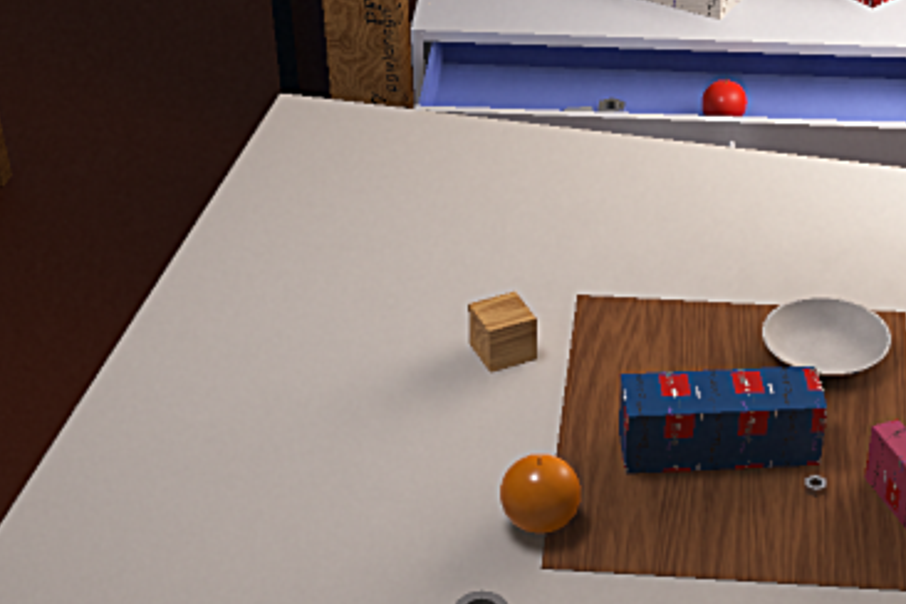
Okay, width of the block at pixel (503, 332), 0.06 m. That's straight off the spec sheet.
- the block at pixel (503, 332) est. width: 0.06 m
